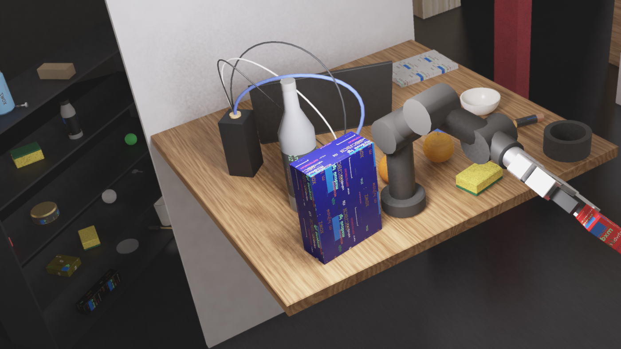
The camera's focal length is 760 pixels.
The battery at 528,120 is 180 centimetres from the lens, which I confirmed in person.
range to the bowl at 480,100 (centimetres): 191.7
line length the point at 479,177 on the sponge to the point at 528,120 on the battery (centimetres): 28.3
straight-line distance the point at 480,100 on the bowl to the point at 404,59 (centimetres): 32.7
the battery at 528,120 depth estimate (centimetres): 180
